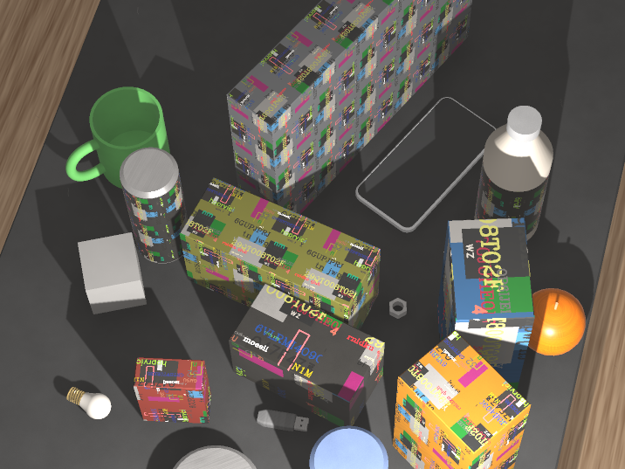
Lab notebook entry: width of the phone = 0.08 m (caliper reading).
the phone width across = 0.08 m
